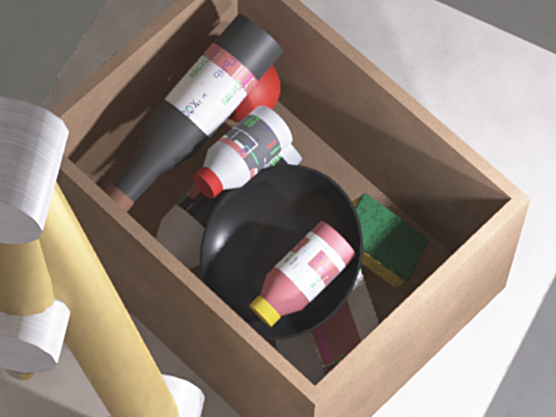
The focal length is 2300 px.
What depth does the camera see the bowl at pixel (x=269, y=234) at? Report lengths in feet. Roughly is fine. 8ft.
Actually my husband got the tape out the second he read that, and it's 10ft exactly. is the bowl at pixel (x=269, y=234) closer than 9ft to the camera No.
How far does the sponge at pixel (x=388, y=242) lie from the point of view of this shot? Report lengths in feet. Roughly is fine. 10ft.
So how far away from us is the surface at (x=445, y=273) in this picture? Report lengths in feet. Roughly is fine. 9ft.
